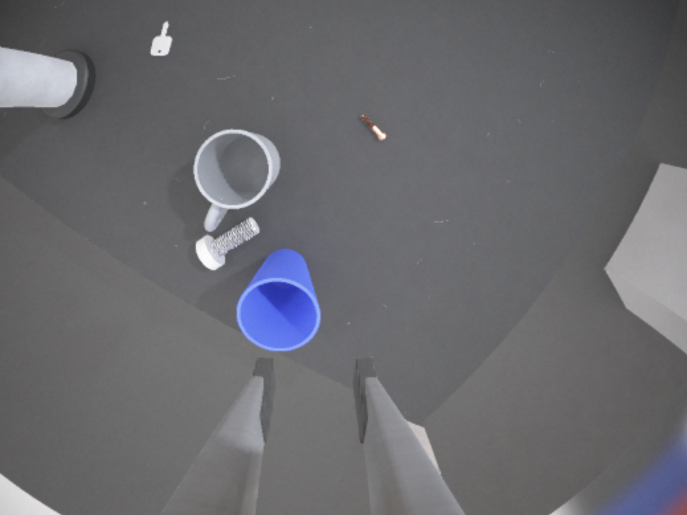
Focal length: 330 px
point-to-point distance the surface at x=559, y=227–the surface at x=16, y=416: 3.102 meters.
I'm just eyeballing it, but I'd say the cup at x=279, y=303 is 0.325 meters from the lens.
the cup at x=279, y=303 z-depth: 0.351 meters.
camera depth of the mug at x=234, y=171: 0.331 meters.
